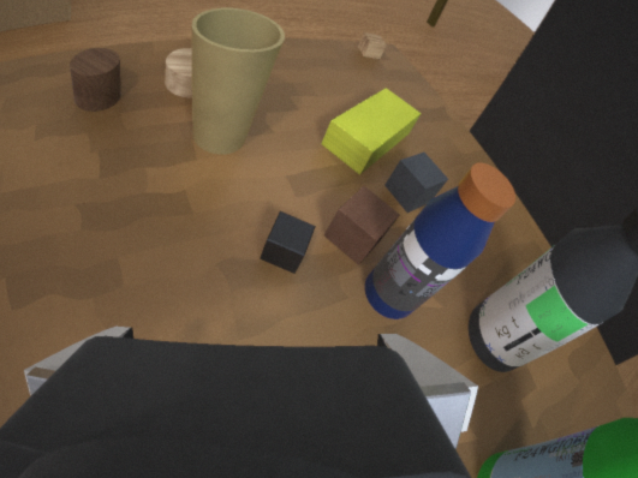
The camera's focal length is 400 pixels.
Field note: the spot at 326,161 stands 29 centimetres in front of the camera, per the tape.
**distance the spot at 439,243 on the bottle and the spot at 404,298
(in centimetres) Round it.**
5

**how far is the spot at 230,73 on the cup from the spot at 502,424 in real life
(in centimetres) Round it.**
26

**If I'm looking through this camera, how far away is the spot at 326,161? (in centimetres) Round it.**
29

